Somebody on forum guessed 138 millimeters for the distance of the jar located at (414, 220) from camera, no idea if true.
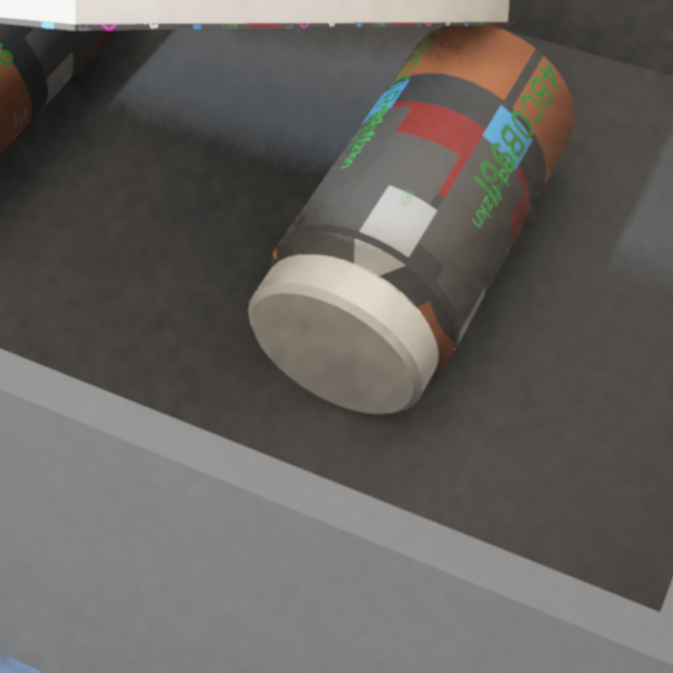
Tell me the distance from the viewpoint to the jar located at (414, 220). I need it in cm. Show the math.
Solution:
Real size ≈ 5.9 cm
Endpoints: (331, 168), (502, 263)
Apparent size = √((502 - 331)² + (263 - 168)²) = 196 px
Focal length ≈ 1180 px
Distance = focal length · real size / apparent size = 1180 · 5.9 / 196 = 35.5 cm
